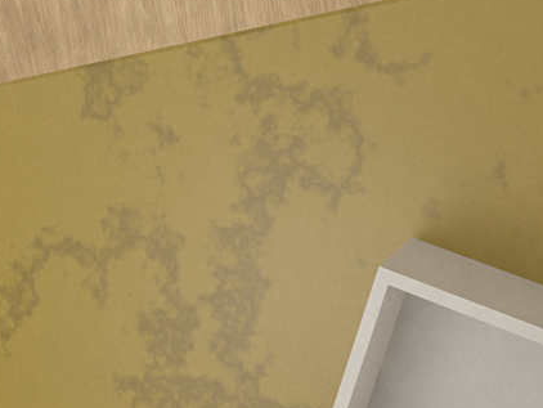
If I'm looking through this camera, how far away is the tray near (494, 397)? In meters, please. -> Around 0.263 metres
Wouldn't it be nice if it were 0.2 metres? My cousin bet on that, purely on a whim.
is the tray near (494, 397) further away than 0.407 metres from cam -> No
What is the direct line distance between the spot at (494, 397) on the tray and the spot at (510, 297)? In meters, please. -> Around 0.053 metres
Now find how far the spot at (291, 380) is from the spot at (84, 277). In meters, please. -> Around 0.103 metres
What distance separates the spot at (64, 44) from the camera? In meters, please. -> Around 1.377 metres
